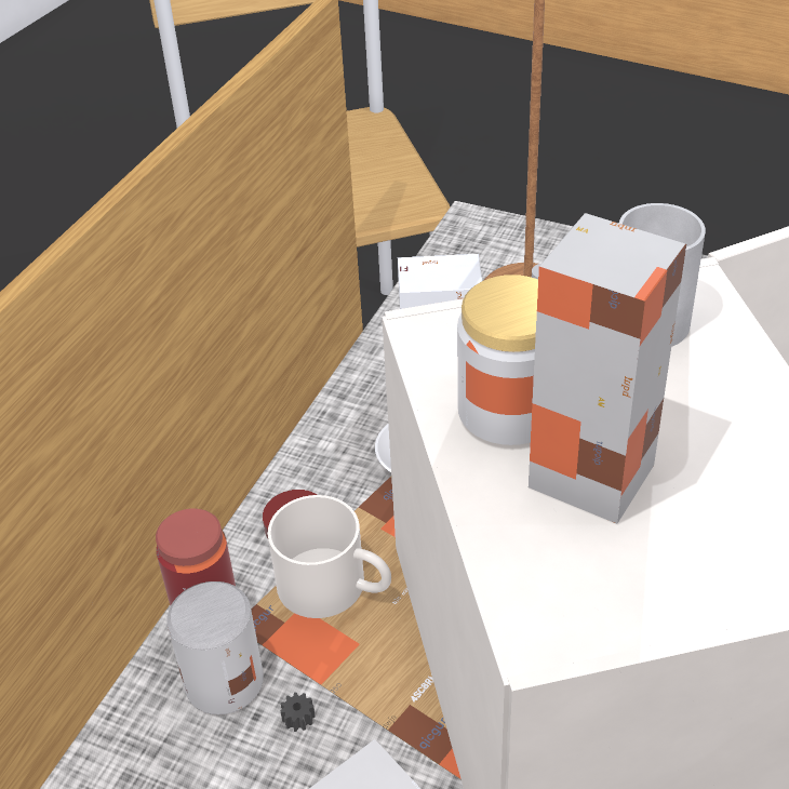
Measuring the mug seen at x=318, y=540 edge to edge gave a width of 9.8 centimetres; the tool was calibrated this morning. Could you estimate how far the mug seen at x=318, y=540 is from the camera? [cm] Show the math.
Physical span ≈ 9.8 cm (given)
Edge pixels: (275, 577), (359, 534)
Span in pixels = √((359 - 275)² + (577 - 534)²) = 94 px
Focal length ≈ 1220 px
Distance = focal length × physical span / span in pixels = 1220 × 9.8 / 94 = 127.2 cm
